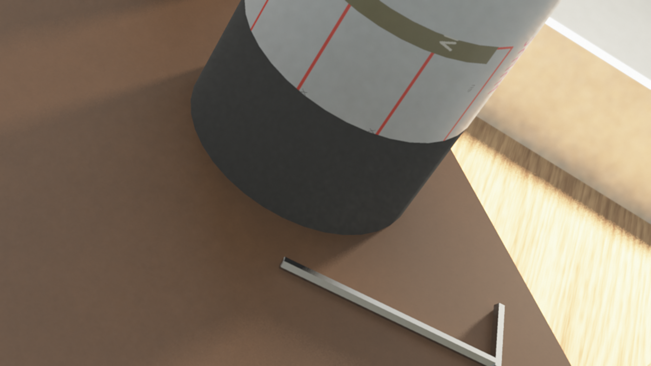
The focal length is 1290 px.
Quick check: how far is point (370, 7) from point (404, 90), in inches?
1 inch.

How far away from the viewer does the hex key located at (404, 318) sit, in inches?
14 inches.

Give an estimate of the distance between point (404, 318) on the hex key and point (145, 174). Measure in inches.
3 inches.

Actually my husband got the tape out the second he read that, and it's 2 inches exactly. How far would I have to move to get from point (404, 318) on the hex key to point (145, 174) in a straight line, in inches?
2 inches.

